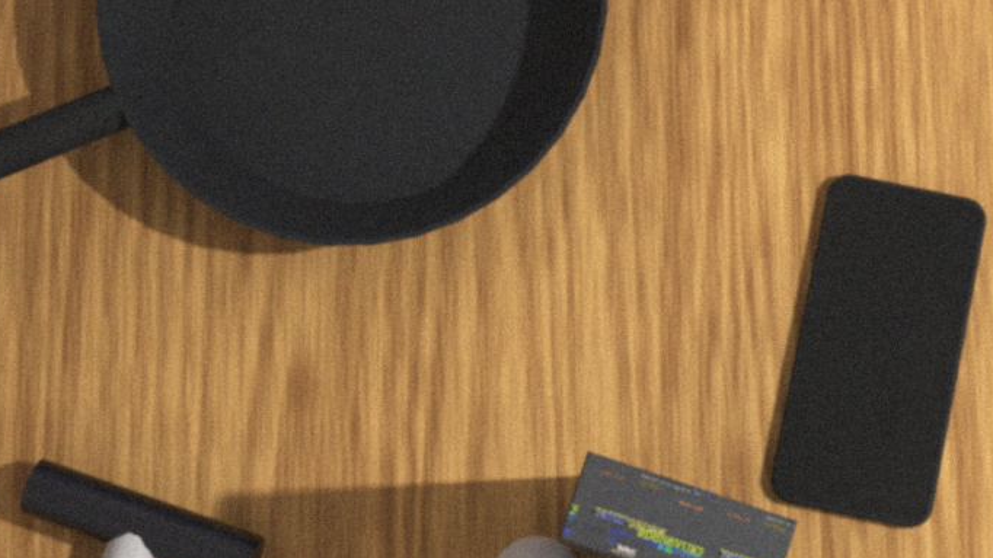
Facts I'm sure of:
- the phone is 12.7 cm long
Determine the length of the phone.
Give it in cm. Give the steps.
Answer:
Physical size = 12.7 cm (given)
So the length is 12.7 cm.
